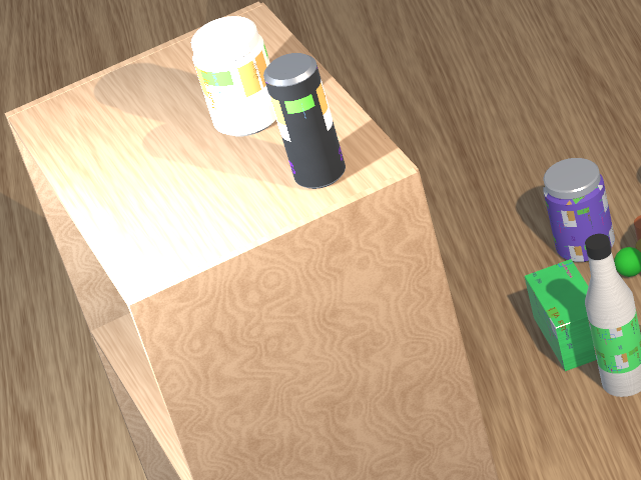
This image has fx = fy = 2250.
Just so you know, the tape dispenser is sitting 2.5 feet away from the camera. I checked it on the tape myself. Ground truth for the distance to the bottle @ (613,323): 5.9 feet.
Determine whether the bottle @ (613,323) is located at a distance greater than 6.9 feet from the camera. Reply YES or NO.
NO
